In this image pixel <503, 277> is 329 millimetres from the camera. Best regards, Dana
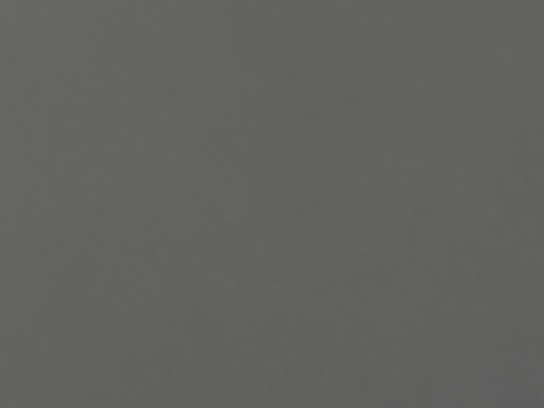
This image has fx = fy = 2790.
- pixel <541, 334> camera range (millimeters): 332
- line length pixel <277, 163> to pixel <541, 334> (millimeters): 44
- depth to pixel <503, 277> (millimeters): 329
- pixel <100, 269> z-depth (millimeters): 291
